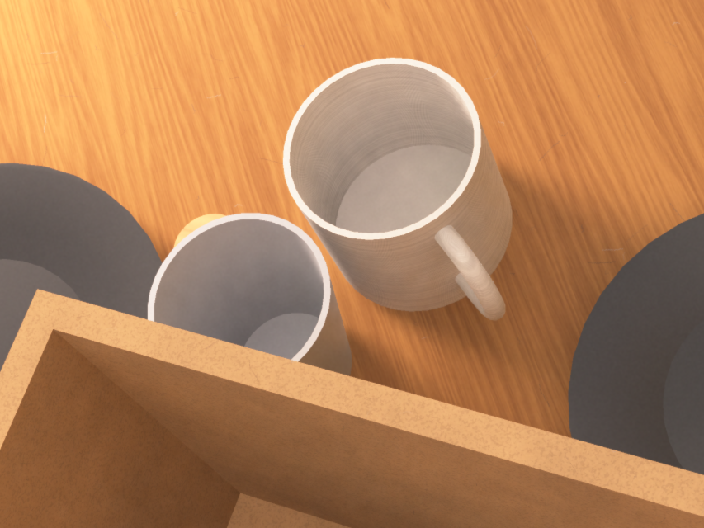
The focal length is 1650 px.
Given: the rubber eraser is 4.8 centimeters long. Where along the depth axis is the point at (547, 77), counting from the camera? That's 83.2 centimeters.
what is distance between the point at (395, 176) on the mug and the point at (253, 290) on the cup I'd say 9.6 centimeters.
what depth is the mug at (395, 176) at Approximately 82.6 centimeters.
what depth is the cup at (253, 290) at Looks like 79 centimeters.
